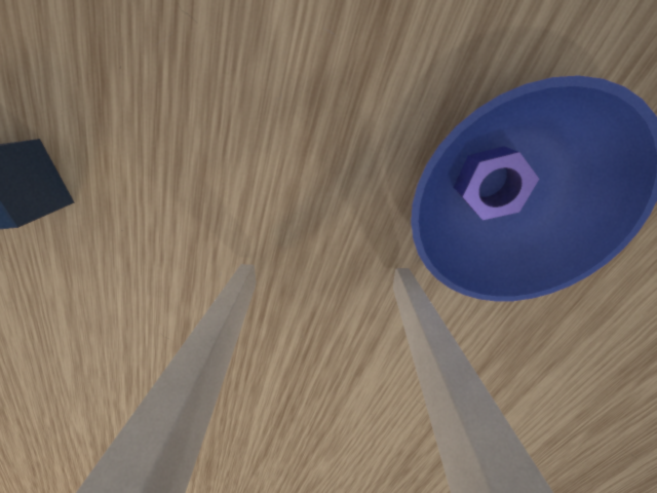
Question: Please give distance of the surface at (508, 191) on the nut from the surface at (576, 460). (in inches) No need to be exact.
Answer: 10 inches

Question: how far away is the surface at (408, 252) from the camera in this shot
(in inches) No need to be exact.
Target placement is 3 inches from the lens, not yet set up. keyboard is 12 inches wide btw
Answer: 6 inches

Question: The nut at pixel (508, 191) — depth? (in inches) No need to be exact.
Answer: 5 inches

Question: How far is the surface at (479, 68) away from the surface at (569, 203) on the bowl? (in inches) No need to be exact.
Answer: 3 inches

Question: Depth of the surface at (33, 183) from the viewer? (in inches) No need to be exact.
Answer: 5 inches

